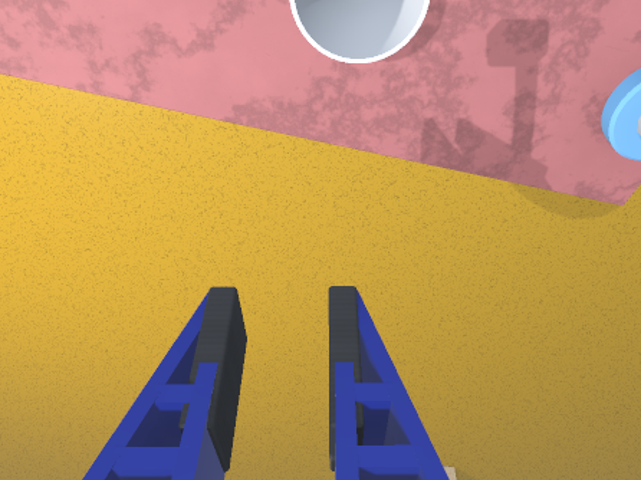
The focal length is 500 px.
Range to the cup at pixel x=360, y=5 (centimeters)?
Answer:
36.8 cm
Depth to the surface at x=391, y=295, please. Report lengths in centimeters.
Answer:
157 cm
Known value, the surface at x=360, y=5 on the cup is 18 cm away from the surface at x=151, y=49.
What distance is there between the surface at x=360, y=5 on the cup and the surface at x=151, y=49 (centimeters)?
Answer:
18 cm
